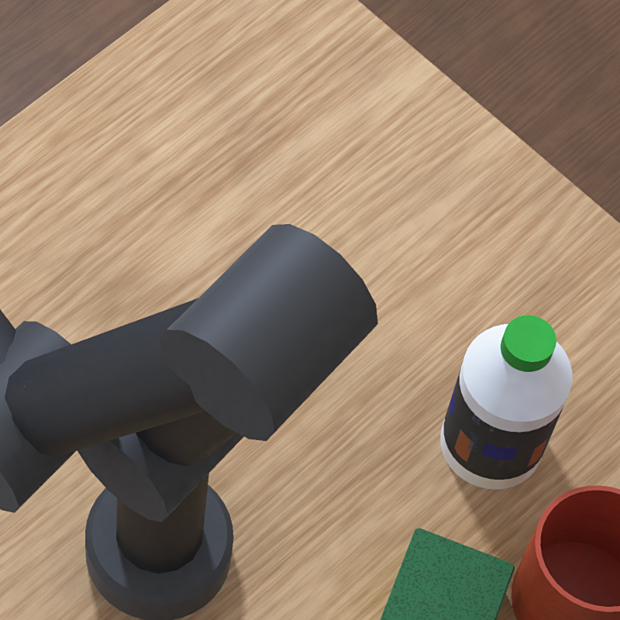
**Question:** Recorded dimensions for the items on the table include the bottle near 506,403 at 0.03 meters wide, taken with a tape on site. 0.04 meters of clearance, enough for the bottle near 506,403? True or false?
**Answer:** True.

